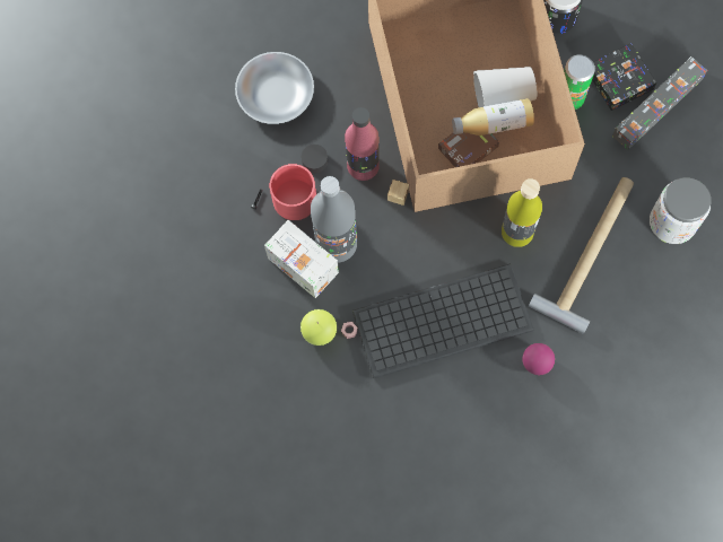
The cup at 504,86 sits 2.4 m from the camera.
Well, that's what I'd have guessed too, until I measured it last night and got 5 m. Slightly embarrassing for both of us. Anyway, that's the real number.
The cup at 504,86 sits 5 m from the camera.
